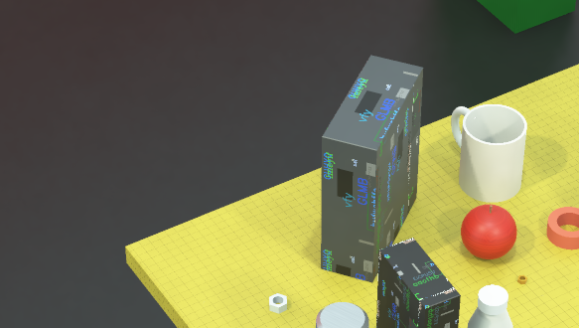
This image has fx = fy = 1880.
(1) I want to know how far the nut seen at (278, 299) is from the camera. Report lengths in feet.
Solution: 6.8 feet
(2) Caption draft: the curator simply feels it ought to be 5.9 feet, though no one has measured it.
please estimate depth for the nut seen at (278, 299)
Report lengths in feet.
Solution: 6.8 feet
